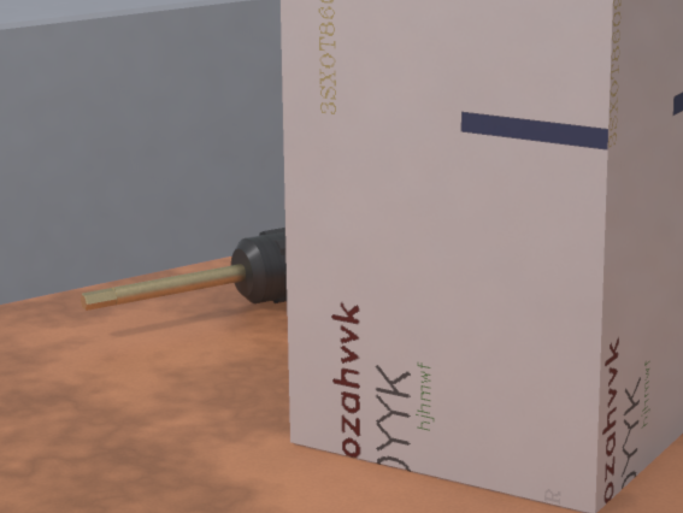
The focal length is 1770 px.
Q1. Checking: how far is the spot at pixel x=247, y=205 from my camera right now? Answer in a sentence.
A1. The scene depth at the spot at pixel x=247, y=205 is 159.3 cm.

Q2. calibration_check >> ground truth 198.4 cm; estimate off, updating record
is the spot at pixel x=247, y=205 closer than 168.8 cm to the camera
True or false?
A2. false

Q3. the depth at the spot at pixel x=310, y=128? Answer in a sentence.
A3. Measured from the camera, the spot at pixel x=310, y=128 is 54.2 cm away.

